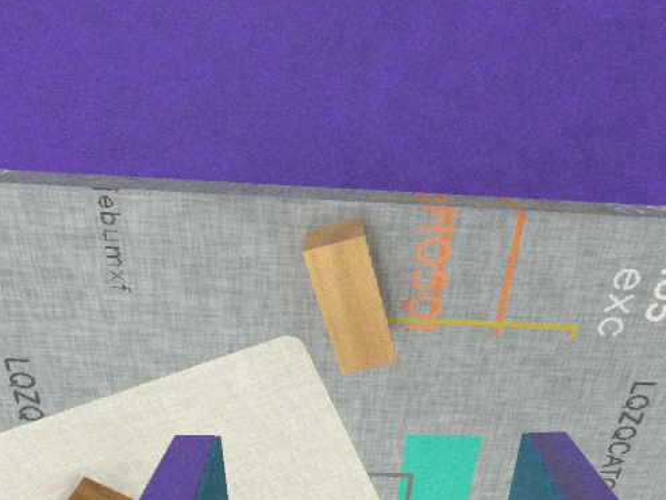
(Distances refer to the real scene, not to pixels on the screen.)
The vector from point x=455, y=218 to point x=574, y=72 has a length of 76.8 cm.
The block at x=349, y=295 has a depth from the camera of 19 cm.
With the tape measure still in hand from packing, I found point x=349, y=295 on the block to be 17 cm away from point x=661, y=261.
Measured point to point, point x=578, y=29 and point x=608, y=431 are 83.2 cm apart.
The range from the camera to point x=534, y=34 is 84.6 cm.
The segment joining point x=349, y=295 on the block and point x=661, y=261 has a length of 17 cm.
